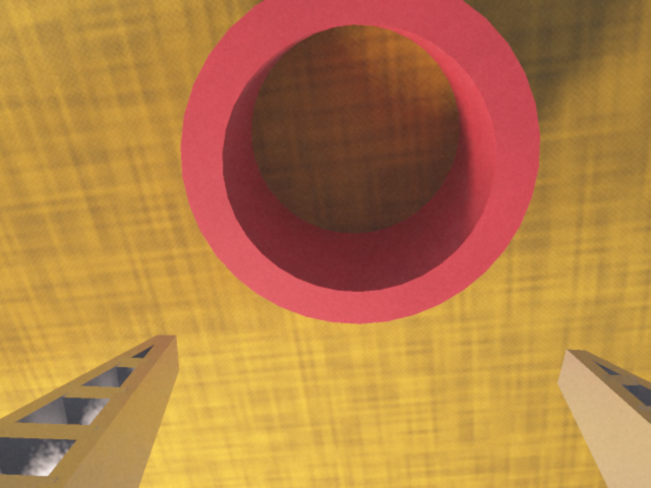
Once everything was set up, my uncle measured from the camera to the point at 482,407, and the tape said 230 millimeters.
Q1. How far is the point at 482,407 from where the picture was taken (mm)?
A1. 230 millimeters

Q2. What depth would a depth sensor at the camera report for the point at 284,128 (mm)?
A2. ~183 millimeters

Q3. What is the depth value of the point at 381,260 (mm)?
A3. ~172 millimeters

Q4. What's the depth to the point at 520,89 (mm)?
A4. ~129 millimeters

